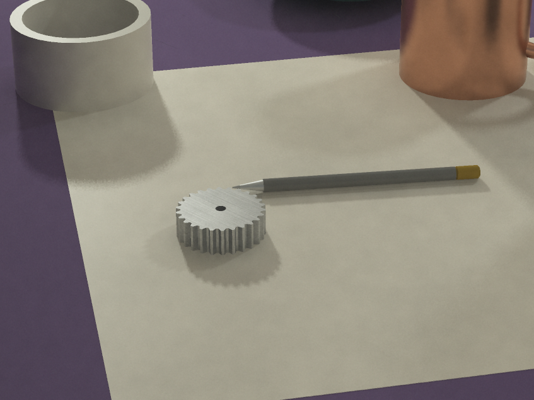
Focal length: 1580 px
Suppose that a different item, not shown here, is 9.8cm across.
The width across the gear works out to 4.8cm.
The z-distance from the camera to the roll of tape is 99.1cm.
